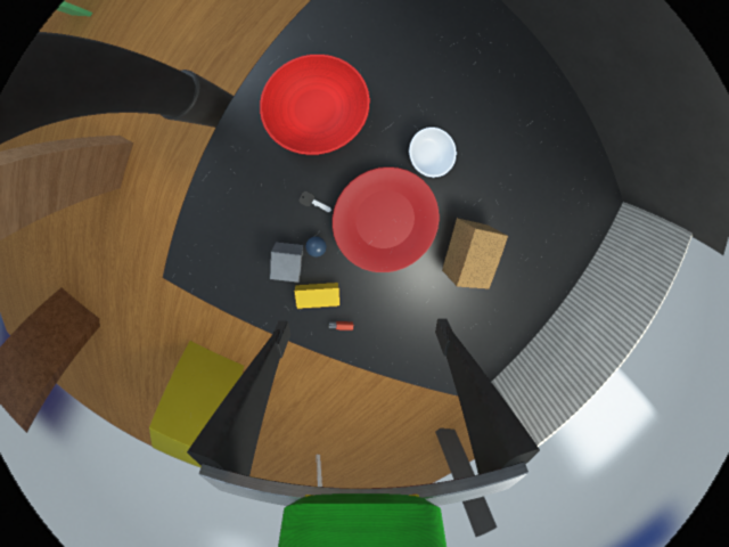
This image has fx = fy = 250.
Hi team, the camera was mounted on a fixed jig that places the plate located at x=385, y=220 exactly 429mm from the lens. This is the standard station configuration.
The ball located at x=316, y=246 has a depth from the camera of 400mm.
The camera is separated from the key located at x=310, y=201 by 395mm.
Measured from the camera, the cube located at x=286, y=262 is 388mm away.
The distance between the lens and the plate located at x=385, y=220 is 429mm.
